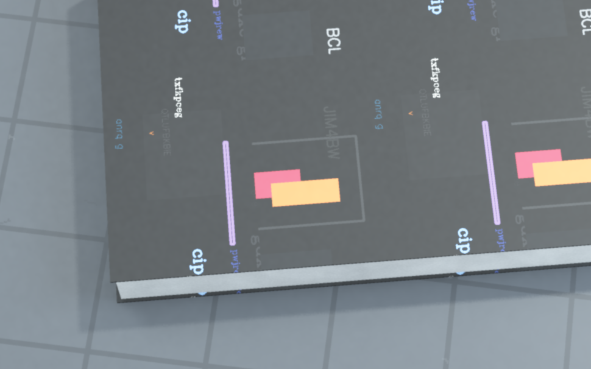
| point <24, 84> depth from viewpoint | 84.7 cm |
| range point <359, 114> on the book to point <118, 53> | 10.8 cm |
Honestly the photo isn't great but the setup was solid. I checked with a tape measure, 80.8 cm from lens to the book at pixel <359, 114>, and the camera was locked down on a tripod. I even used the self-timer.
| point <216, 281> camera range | 79.6 cm |
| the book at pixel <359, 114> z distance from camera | 80.8 cm |
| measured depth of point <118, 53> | 82 cm |
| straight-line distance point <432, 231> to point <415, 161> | 3.2 cm |
